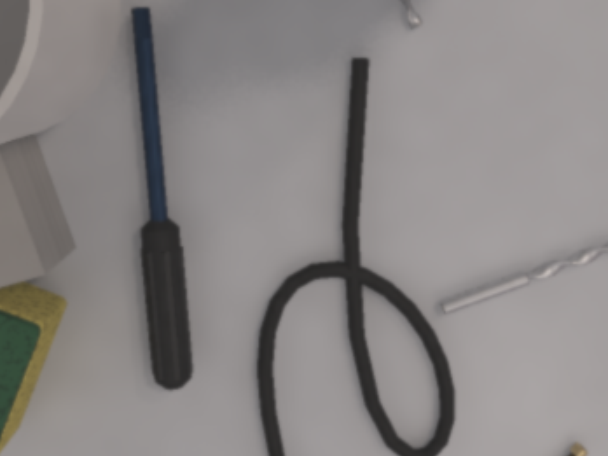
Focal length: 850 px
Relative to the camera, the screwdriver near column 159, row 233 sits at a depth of 11.5 inches.
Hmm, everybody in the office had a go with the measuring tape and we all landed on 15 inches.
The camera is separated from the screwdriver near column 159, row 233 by 15 inches.
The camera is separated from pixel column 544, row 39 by 15 inches.
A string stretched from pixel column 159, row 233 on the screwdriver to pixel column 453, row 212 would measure 5.3 inches.
